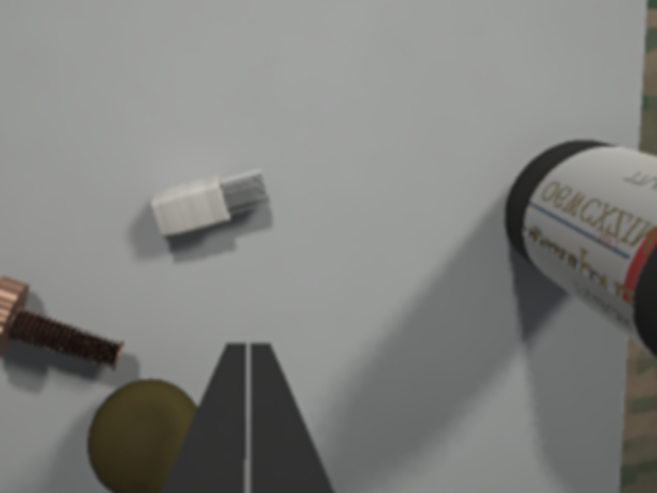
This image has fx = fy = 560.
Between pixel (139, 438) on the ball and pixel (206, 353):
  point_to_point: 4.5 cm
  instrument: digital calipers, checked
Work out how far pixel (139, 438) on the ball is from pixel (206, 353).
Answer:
4.5 cm
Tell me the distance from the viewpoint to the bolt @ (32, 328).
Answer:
18.8 cm
